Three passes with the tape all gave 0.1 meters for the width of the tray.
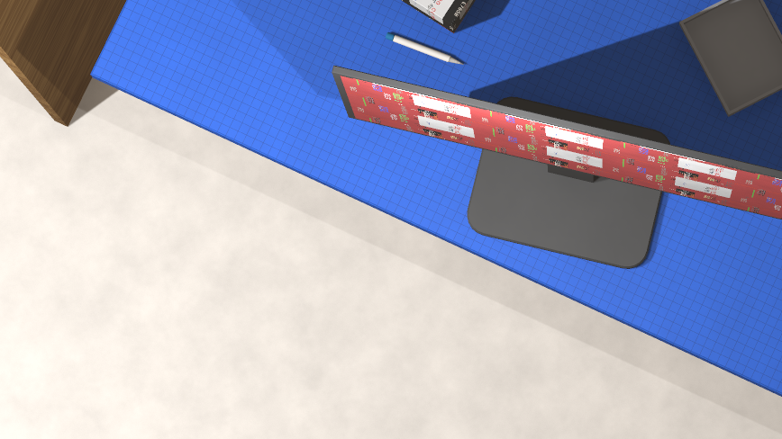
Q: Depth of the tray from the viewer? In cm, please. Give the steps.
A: True span ≈ 10.0 cm (given)
Edges: (704, 69), (779, 30)
Span in pixels = √((779 − 704)² + (69 − 30)²) = 85 px
Focal length ≈ 4060 px
Depth = focal length × true span / span in pixels = 4060 × 10.0 / 85 = 477.6 cm
